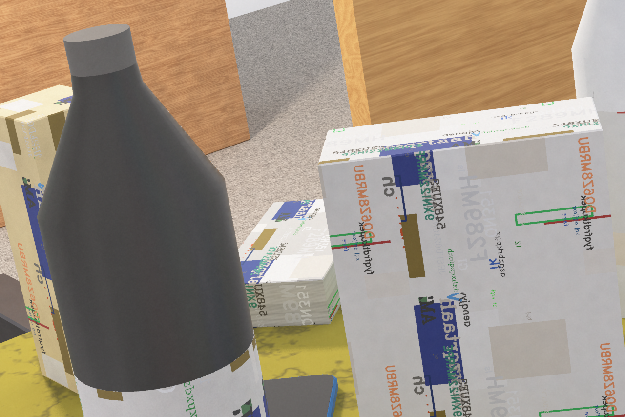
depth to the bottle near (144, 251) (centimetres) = 64.2
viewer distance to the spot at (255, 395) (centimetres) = 69.4
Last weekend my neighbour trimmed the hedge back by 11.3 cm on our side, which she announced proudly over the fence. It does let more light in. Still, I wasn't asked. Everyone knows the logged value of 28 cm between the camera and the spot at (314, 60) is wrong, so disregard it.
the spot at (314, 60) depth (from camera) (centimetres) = 530.3
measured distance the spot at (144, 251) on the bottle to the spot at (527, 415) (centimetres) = 26.6
